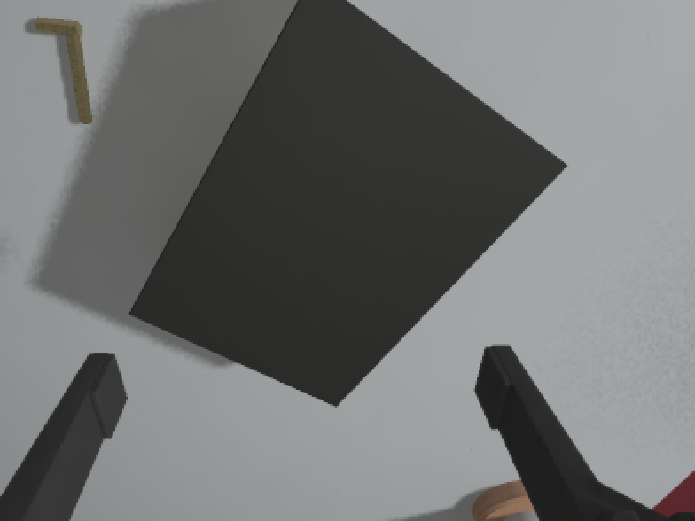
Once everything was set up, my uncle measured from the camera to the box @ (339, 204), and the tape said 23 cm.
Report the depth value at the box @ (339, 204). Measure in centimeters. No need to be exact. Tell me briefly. From what you told me, 23 cm.
